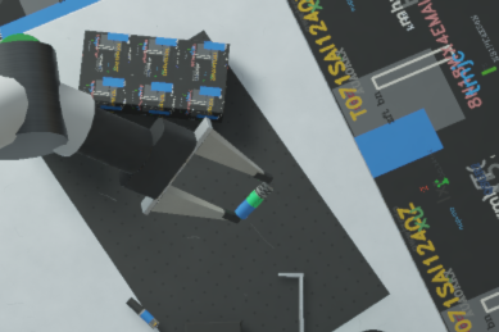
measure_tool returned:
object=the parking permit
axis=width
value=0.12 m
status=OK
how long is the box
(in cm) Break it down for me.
Distance ≈ 224.0 cm
Opposite edges: (81, 69), (225, 83)
Size in the image = sqrt((225 - 81)^2 + (83 - 69)^2) = 145 px
Focal length ≈ 1930 px
Physical size = distance * size in the image / focal length = 224.0 * 145 / 1930 = 16.8 cm
